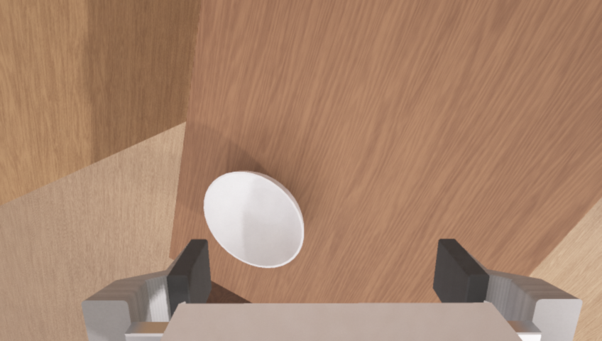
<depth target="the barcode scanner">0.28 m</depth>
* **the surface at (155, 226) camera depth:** 2.03 m.
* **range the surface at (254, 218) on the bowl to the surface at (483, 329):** 0.49 m.
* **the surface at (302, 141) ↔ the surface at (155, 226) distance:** 1.82 m.
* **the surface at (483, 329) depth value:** 0.09 m.
